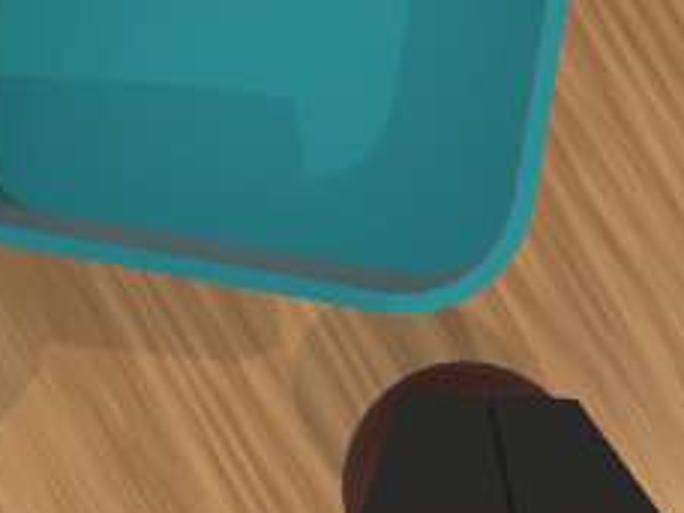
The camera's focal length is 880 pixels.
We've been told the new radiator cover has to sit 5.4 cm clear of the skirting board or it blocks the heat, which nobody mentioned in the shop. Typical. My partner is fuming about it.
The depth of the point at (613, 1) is 16.3 cm.
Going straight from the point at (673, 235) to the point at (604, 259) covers 1.3 cm.
